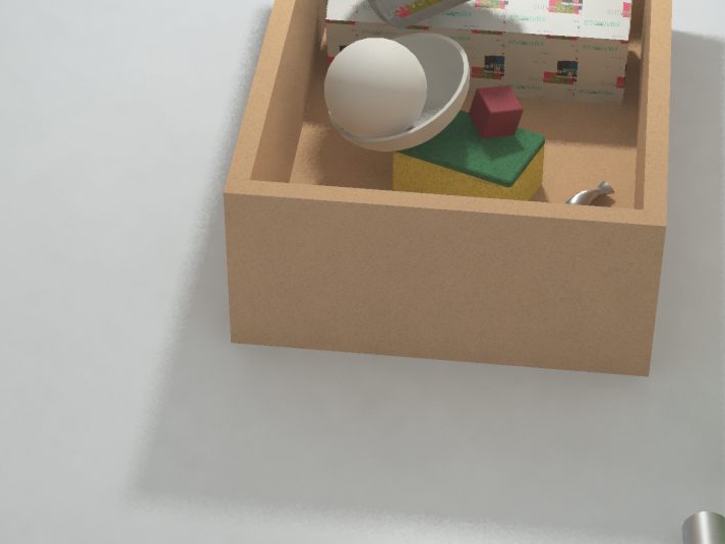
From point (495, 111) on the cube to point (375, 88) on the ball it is 9 cm.
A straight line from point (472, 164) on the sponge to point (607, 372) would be 18 cm long.
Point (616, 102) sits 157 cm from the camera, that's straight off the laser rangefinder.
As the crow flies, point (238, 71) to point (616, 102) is 27 cm.
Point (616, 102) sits 157 cm from the camera.
